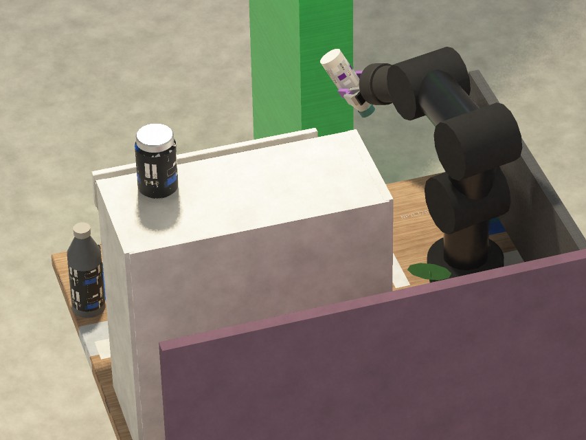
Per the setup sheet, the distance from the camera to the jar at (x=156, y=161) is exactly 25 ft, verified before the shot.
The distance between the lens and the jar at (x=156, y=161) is 25 ft.
